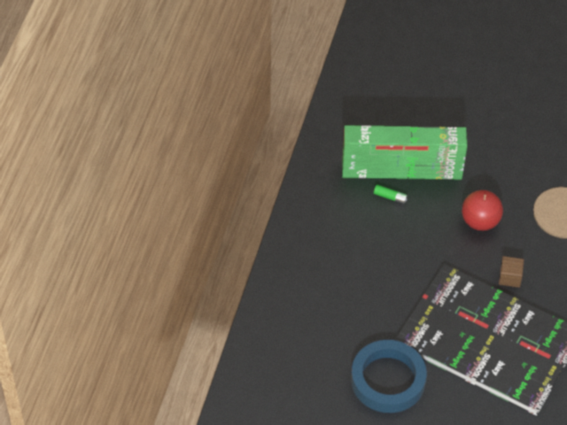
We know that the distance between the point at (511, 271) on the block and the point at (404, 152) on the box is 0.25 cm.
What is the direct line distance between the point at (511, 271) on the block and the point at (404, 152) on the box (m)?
That 0.25 cm doesn't fit this picture. I'd estimate 0.25 m.
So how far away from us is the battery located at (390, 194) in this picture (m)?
2.63 m.
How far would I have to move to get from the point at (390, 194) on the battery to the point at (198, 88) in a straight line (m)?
0.5 m.
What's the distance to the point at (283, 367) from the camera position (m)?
2.47 m.
